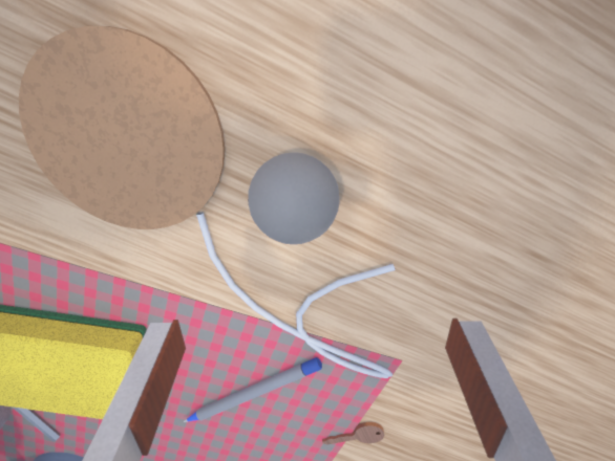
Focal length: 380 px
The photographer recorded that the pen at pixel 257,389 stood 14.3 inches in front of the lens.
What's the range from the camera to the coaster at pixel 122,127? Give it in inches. roughly 9.8 inches
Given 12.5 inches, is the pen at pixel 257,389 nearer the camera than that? nope
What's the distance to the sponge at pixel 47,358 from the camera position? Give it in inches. roughly 12.5 inches
